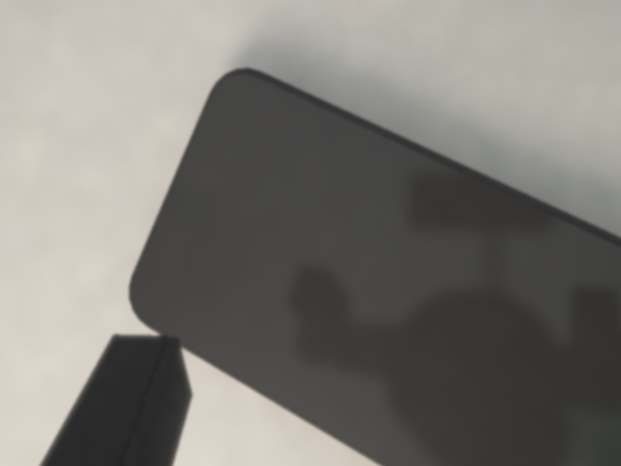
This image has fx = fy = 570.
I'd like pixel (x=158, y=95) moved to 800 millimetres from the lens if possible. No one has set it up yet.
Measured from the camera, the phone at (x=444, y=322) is 132 millimetres away.
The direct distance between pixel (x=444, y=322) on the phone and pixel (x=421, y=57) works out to 65 millimetres.
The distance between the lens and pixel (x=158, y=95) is 158 millimetres.
